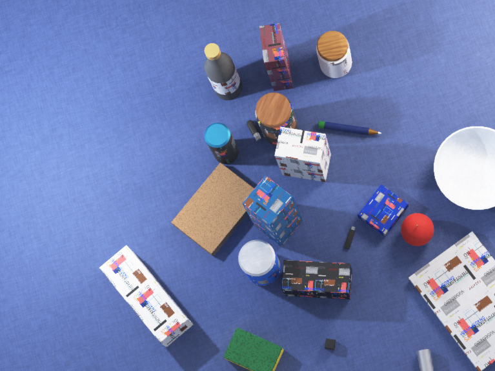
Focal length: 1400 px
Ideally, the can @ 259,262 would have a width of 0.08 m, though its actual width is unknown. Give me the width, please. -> 0.07 m
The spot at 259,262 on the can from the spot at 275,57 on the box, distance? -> 0.41 m
